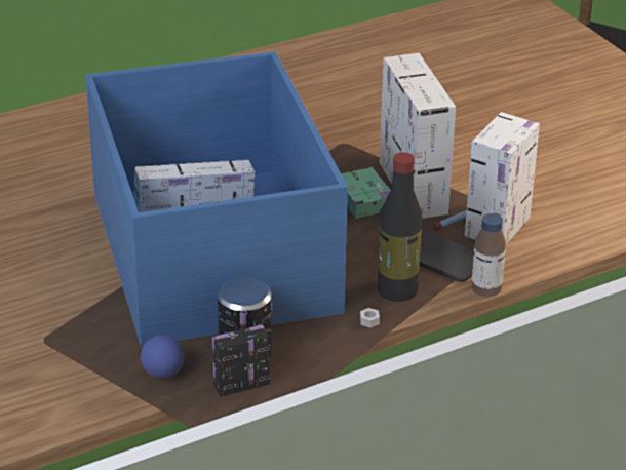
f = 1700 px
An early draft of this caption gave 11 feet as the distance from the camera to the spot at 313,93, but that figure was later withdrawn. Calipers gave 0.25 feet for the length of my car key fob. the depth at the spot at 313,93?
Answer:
9.8 feet
